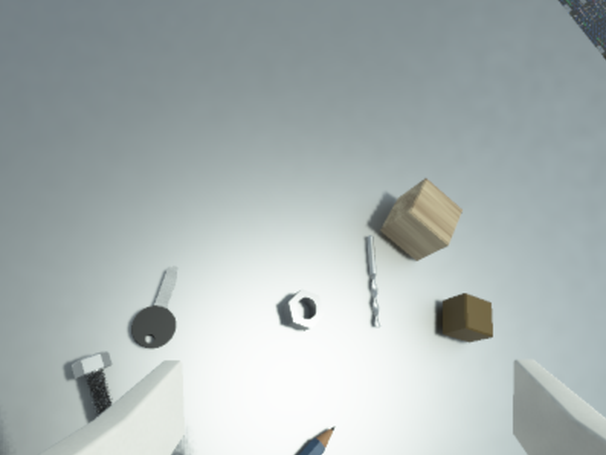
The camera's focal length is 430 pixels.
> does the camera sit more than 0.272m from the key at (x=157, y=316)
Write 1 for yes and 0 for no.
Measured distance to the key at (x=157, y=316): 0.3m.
1
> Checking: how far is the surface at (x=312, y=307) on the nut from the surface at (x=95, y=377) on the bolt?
roughly 0.154m
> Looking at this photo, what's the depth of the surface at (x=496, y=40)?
roughly 0.662m
